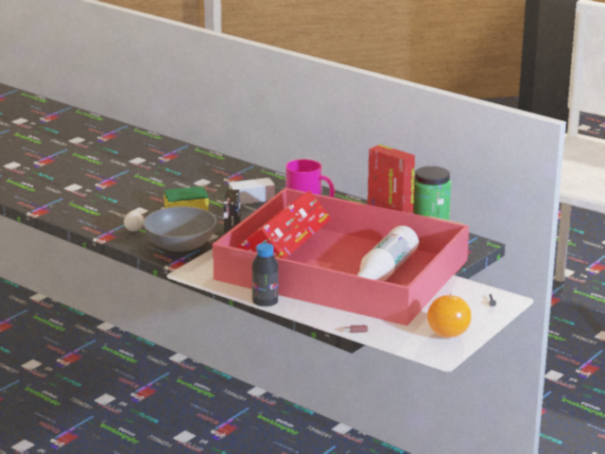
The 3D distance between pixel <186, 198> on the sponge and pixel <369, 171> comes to 0.4m.
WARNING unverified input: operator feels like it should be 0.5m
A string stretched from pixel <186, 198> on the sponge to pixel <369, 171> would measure 0.4m.
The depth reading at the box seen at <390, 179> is 2.9m.
